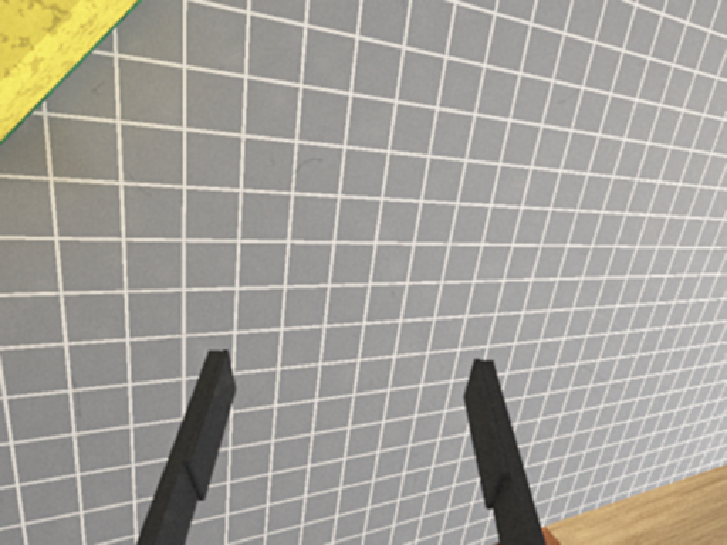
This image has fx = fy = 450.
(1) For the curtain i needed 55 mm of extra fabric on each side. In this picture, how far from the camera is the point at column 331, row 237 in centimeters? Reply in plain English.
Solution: Its depth is about 15.6 cm.
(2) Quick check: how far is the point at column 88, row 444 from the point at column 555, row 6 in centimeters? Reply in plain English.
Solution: Looks like 22.1 cm.
